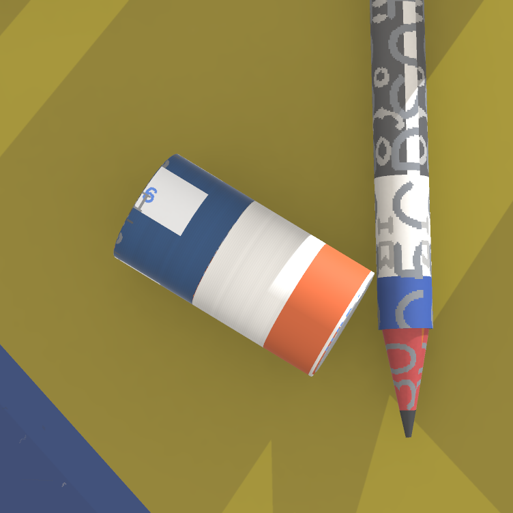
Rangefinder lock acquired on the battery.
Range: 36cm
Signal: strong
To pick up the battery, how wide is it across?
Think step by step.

Distance from the camera: about 36.0 cm (your figure)
Endpoints: (209, 315), (272, 211)
Size in the image = sqrt((272 - 209)^2 + (315 - 211)^2) = 122 px
Focal length: about 1590 px
Real size = distance from the camera * size in the image / focal length = 36.0 * 122 / 1590 = 2.8 cm
